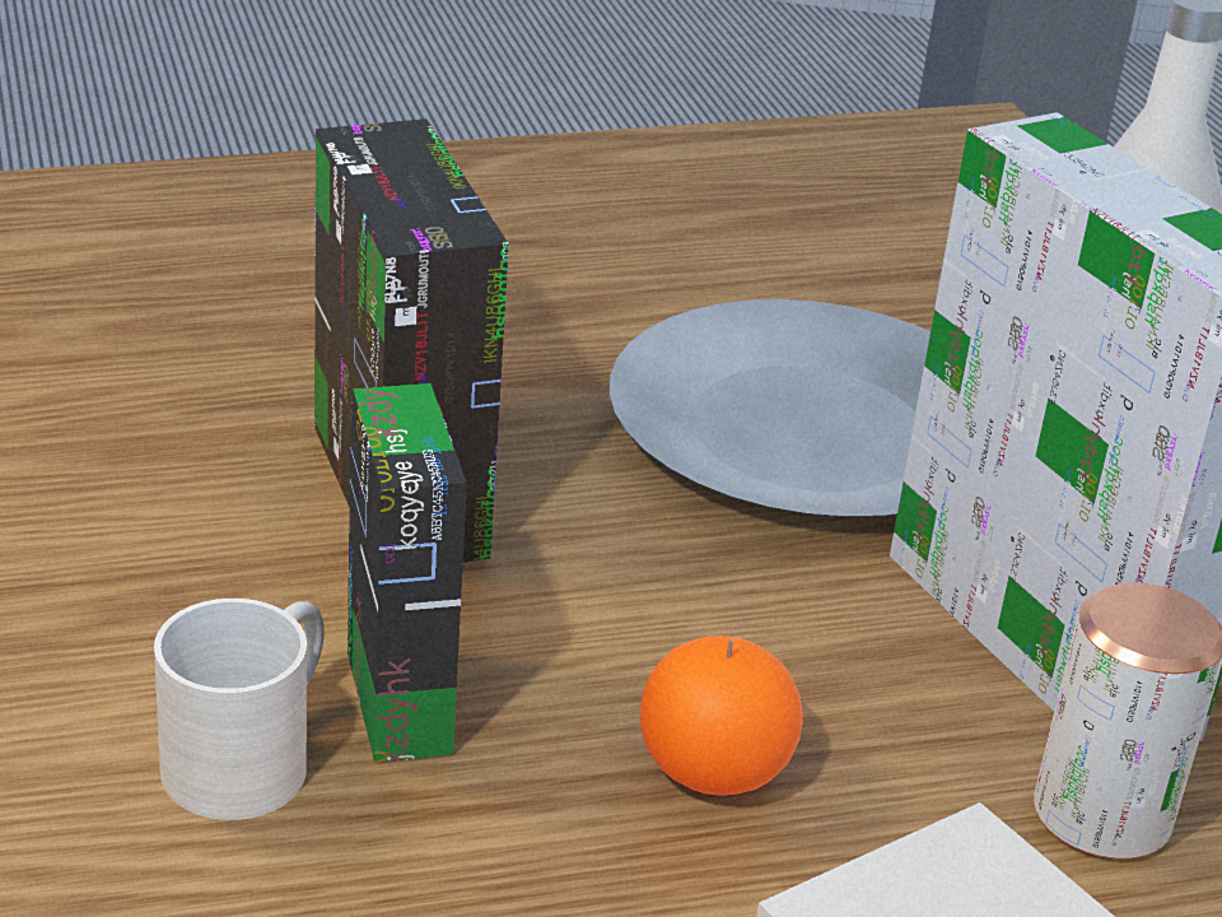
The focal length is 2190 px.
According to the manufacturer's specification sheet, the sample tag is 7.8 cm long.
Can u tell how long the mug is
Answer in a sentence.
The span of the mug along its longest direction is 10.6 cm.
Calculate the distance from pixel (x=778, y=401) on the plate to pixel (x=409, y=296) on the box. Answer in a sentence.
The 3D distance between pixel (x=778, y=401) on the plate and pixel (x=409, y=296) on the box comes to 34.7 cm.
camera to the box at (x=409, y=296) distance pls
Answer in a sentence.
The scene depth at the box at (x=409, y=296) is 112.8 cm.
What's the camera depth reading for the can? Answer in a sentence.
The distance from the camera to the can is 99.8 cm.
